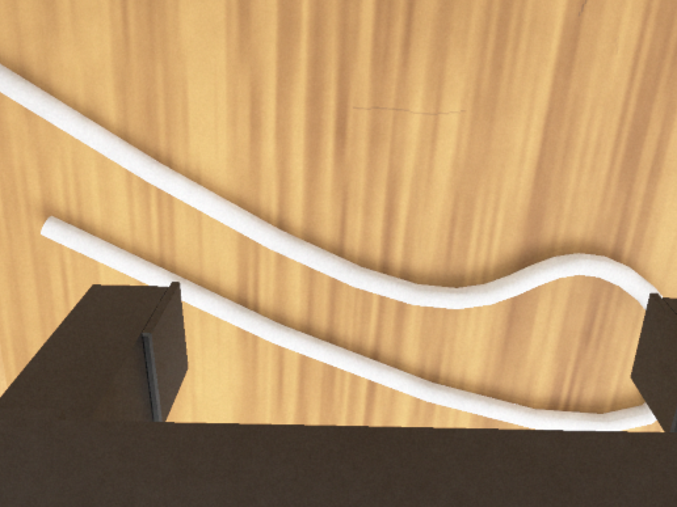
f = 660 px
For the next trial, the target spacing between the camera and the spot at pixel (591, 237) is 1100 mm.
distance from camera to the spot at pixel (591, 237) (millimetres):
170
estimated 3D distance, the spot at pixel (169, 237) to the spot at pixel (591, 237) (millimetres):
111
